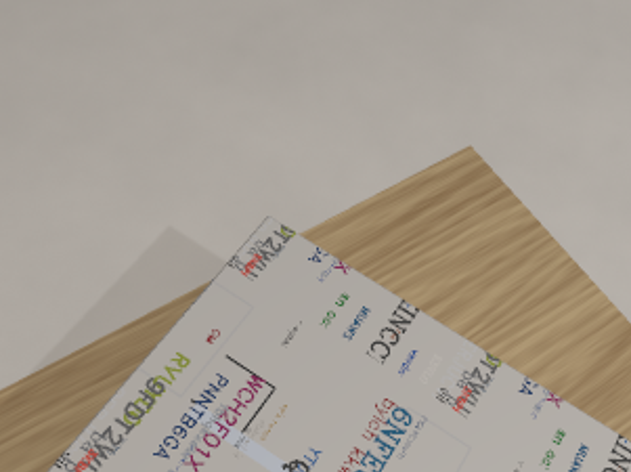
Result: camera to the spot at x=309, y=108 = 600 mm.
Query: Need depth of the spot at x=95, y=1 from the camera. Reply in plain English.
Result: 629 mm.
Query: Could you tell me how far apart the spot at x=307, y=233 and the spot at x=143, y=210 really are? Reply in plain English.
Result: It comes to 102 mm.
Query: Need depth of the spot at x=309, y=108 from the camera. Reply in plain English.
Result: Based on your figure, 600 mm.
